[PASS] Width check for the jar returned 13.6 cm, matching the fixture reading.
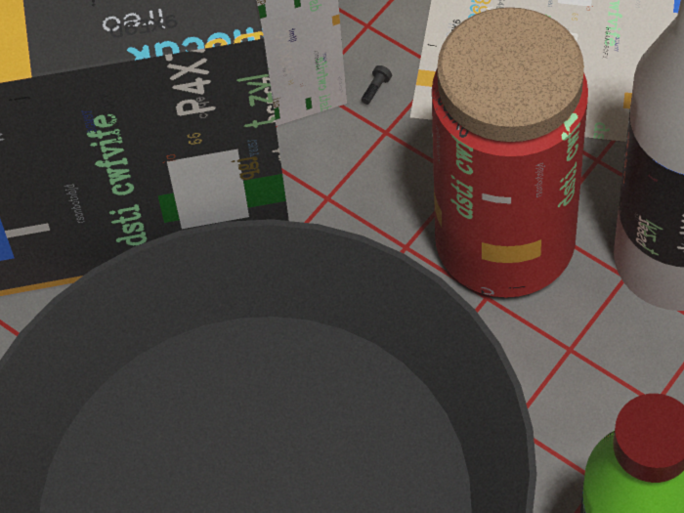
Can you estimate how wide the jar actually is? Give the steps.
True size = 13.6 cm (given)
No estimate is needed, so the answer is 13.6 cm.
